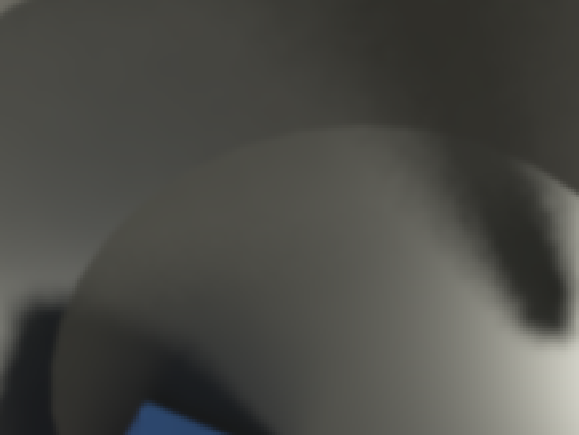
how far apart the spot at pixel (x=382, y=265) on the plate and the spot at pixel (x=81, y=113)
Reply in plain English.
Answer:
Estimated: 49 millimeters.
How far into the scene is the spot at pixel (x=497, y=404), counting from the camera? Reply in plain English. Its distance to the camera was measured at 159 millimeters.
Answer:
That's 159 millimeters.
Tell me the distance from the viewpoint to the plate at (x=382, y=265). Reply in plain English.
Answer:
148 millimeters from the camera.
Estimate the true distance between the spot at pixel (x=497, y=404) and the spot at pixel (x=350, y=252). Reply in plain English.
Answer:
It comes to 35 millimeters.
